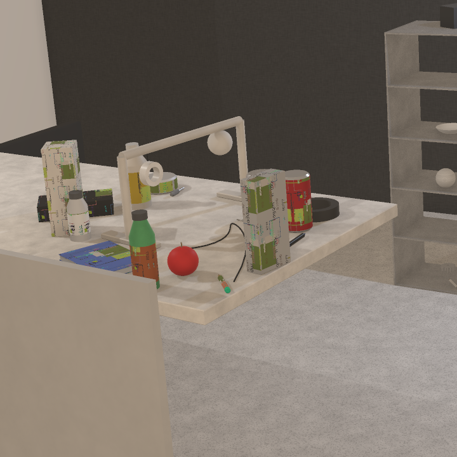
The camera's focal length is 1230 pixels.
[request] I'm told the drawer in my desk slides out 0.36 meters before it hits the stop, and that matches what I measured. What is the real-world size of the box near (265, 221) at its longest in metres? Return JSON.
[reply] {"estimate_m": 0.19}
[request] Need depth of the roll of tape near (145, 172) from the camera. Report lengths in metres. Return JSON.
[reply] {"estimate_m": 2.6}
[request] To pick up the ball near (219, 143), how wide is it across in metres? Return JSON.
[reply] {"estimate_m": 0.06}
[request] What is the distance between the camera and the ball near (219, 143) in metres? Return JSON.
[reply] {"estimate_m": 2.75}
